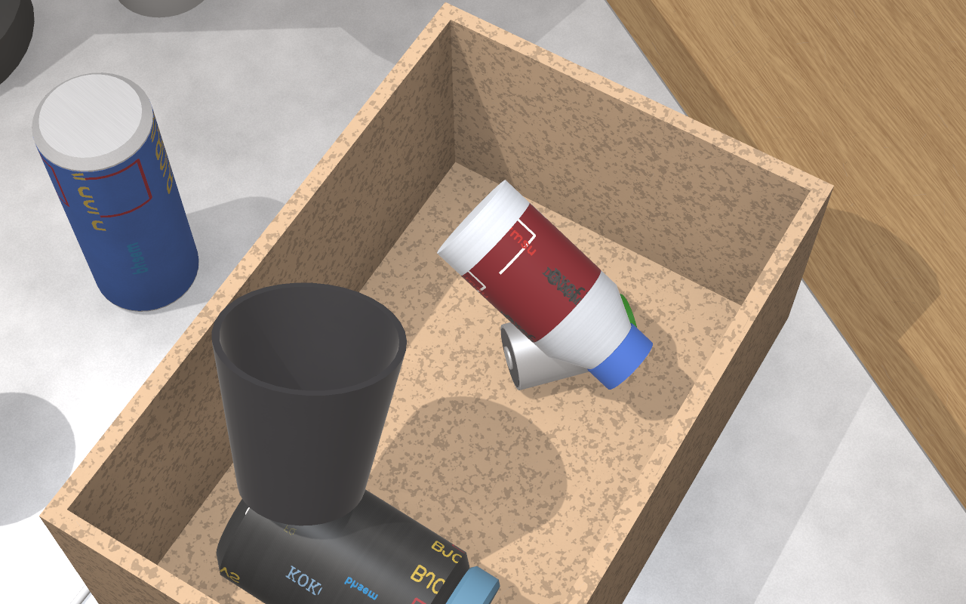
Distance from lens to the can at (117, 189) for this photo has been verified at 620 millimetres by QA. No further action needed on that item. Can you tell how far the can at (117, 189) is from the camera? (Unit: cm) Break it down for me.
Depth ≈ 62.0 cm (from the question)
No estimate is needed, so the answer is 62.0 cm.
